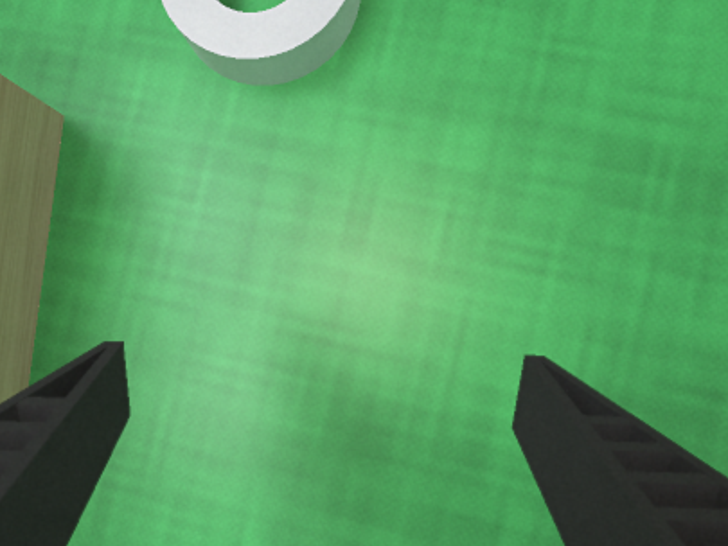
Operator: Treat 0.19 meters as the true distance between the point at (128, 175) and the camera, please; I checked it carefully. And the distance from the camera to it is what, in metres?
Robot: 0.19 meters
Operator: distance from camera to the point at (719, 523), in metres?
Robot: Around 0.074 meters
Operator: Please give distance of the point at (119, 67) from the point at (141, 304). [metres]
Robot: Around 0.079 meters
